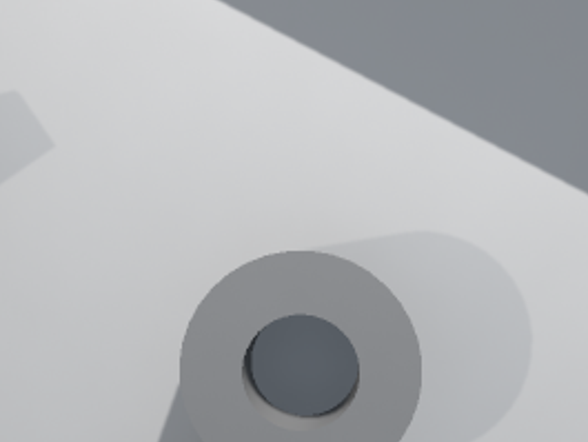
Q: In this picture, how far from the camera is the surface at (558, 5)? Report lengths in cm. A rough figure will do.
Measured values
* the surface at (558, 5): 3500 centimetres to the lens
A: That 3500 centimetres doesn't fit this picture. I'd estimate 21 centimetres.
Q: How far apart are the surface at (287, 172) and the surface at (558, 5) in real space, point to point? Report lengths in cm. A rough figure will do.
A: Close to 9 centimetres.
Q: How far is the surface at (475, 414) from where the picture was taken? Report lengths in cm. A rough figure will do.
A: The depth is 21 centimetres.
